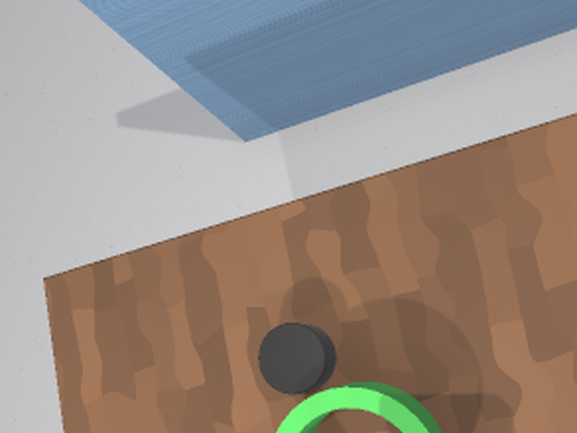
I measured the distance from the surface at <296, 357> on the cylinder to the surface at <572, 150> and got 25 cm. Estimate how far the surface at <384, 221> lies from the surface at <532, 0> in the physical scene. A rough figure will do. Approximately 79 cm
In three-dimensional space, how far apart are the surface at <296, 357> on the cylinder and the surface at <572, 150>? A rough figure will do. 25 cm
